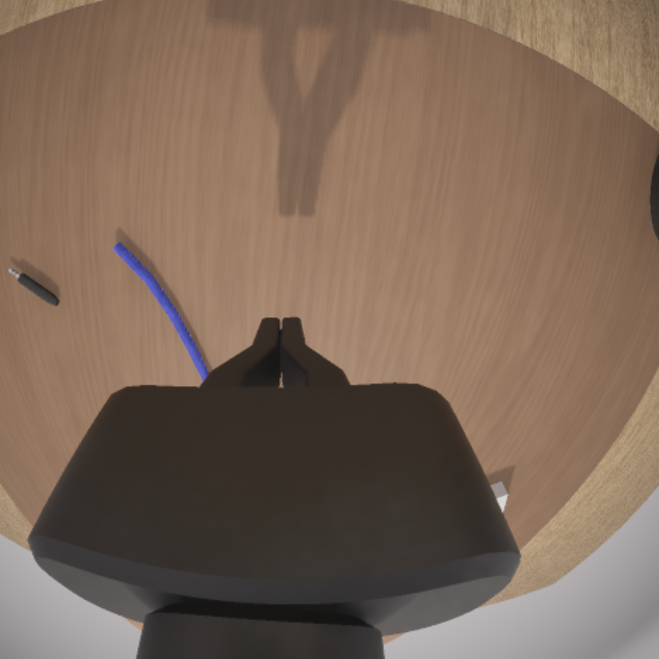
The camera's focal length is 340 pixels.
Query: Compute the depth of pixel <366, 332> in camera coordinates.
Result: 200 millimetres
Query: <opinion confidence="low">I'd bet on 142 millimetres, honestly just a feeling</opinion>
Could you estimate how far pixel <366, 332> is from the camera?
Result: 200 millimetres
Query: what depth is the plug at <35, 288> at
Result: 166 millimetres
